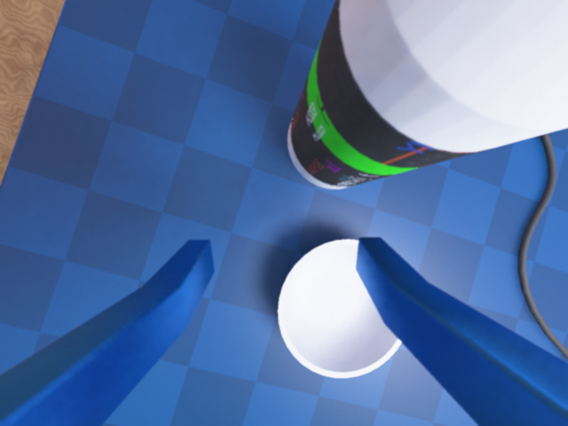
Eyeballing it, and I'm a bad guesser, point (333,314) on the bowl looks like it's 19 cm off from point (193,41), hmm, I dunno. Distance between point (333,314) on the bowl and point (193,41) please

About 20.4 cm.

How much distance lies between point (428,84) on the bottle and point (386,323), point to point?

About 6.4 cm.

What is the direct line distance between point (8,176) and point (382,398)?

About 28.5 cm.

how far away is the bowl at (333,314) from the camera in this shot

About 15.7 cm.

